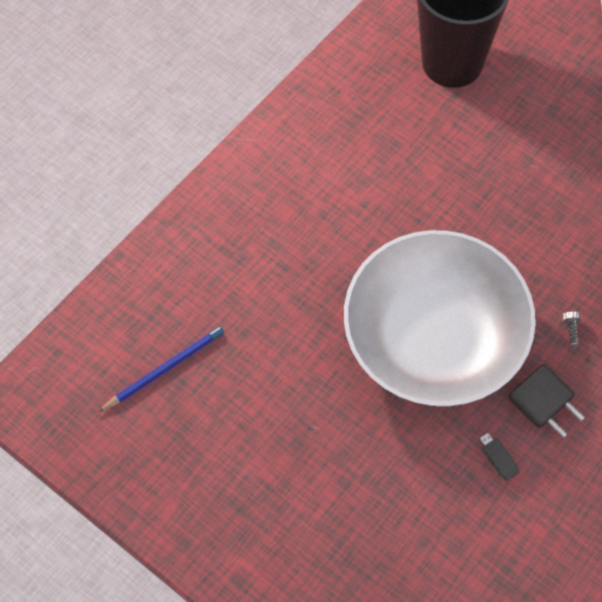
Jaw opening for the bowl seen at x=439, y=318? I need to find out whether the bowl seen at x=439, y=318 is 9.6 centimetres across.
13.9 centimetres

